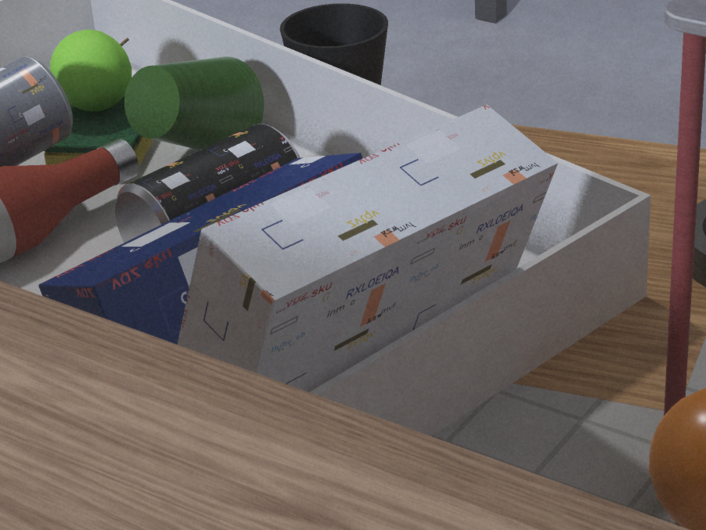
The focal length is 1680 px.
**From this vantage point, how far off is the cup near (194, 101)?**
About 120 cm.

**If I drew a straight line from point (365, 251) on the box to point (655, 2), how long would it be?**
Approximately 274.9 cm.

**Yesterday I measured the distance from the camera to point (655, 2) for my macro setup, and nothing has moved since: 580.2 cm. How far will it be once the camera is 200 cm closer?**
That would be 380.2 cm.

